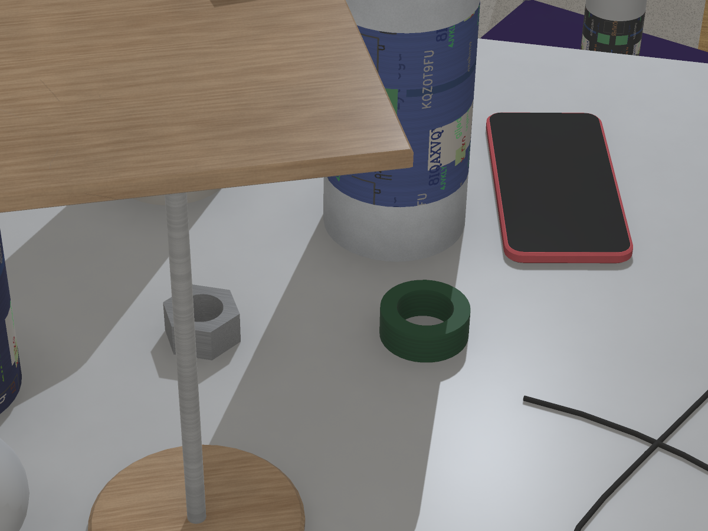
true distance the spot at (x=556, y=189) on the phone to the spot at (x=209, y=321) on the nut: 10.1 in
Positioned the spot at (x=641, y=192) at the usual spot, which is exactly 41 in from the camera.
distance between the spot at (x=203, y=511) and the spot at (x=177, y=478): 1.3 in
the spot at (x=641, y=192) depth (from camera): 41 in
